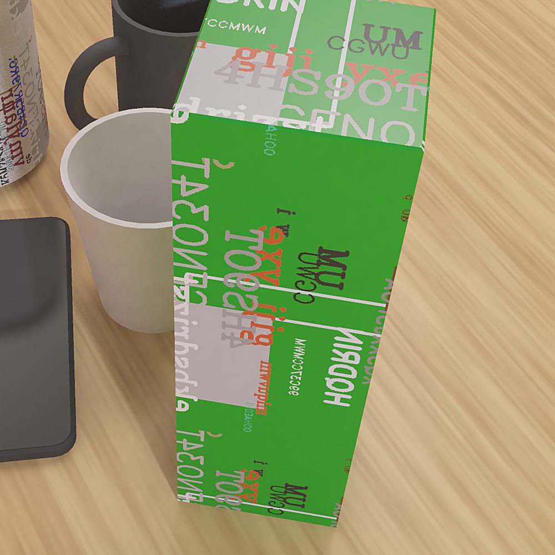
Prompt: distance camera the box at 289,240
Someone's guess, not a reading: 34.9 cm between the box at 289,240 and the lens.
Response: Approximately 30.4 cm.

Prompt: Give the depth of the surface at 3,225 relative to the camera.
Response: Roughly 52.4 cm.

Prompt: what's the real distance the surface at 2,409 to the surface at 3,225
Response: It comes to 11.4 cm.

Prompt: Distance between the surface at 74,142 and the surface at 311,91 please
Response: Estimated: 19.8 cm.

